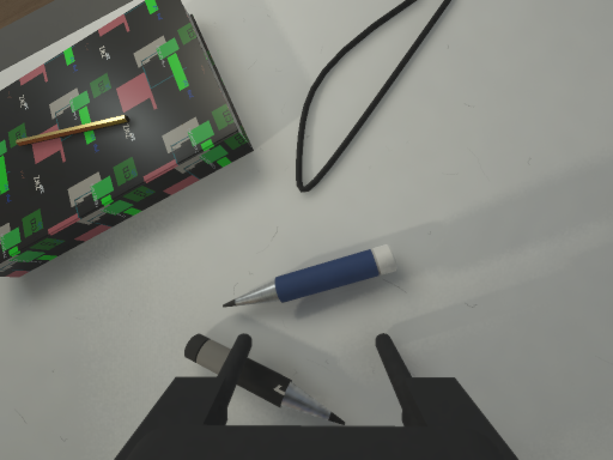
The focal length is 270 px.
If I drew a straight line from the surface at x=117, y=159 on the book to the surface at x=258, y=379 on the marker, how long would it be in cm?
14.6

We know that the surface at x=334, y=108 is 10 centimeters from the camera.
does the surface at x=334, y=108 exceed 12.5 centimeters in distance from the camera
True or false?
false

